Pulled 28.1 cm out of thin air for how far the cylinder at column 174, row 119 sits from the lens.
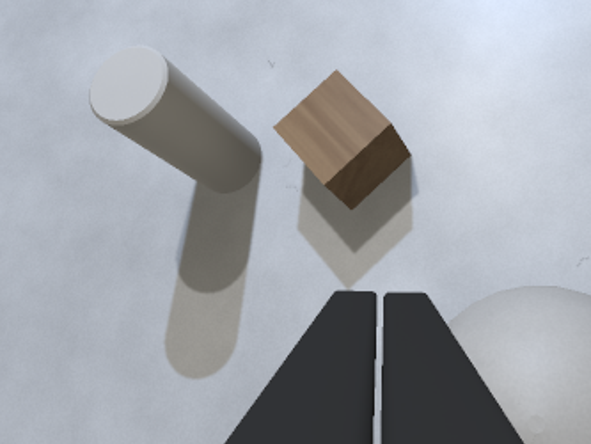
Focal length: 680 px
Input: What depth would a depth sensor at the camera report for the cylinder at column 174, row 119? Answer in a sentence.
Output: I'd estimate 20.9 cm.
